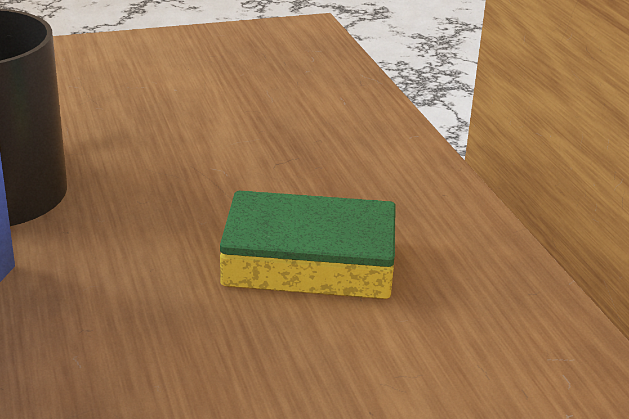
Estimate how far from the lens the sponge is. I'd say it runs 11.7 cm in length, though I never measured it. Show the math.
True size: about 8.8 cm
Opposite edges: (222, 237), (394, 250)
Size in the image = sqrt((394 - 222)^2 + (250 - 237)^2) = 172 px
Focal length: about 1050 px
Distance from the camera = focal length * true size / size in the image = 1050 * 8.8 / 172 = 53.7 cm
